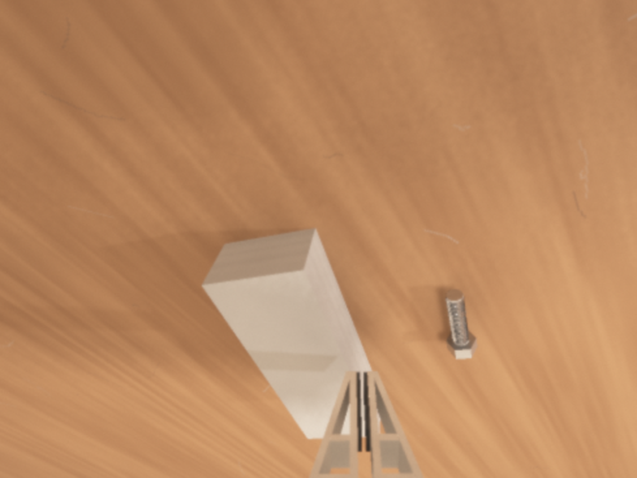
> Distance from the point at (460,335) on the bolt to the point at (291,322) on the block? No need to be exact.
roughly 6 cm
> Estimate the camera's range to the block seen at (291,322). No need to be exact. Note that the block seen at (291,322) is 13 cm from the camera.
13 cm
